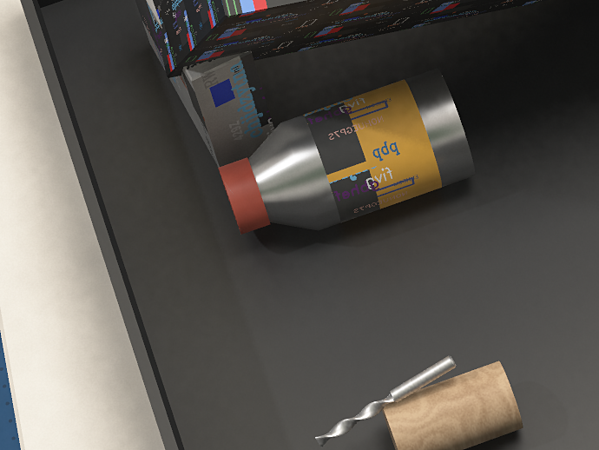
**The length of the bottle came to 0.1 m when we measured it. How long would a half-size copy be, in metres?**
0.05 m

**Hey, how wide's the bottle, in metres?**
0.05 m

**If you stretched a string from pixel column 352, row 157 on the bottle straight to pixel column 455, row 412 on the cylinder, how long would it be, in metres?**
0.12 m

